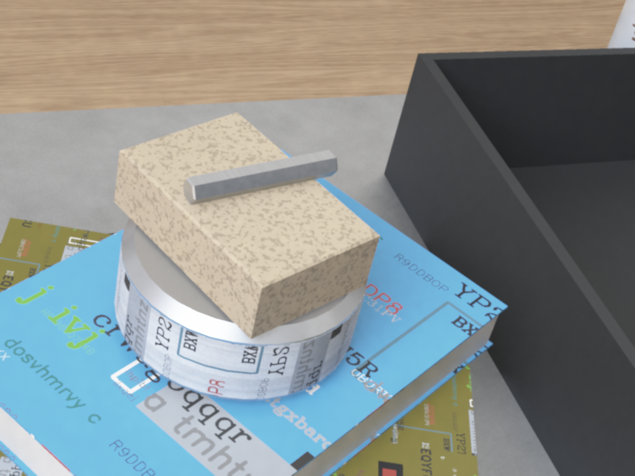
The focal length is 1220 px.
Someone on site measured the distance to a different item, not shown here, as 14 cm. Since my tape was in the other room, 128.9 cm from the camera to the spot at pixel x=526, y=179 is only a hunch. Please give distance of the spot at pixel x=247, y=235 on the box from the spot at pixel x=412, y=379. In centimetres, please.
about 9 cm
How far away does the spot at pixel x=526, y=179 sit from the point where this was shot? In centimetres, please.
about 65.6 cm
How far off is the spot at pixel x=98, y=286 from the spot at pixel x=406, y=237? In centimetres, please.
about 12.7 cm
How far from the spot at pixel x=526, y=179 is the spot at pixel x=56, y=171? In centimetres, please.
about 24.8 cm
